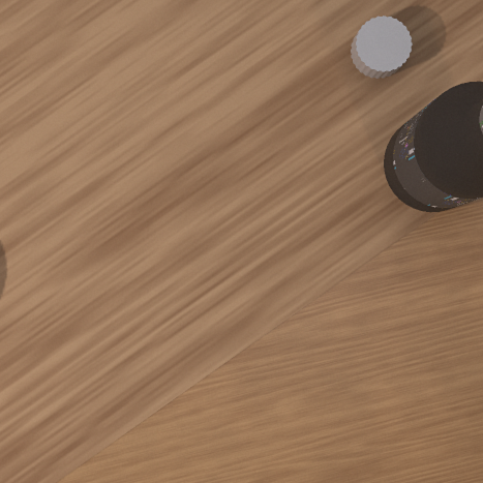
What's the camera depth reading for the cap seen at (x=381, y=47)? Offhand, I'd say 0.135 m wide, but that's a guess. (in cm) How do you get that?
True span: about 3.7 cm
Opposite edges: (358, 68), (402, 24)
Apparent span = sqrt((402 - 358)^2 + (68 - 24)^2) = 62 px
Focal length: about 1470 px
Distance = focal length * true span / apparent span = 1470 * 3.7 / 62 = 87.7 cm
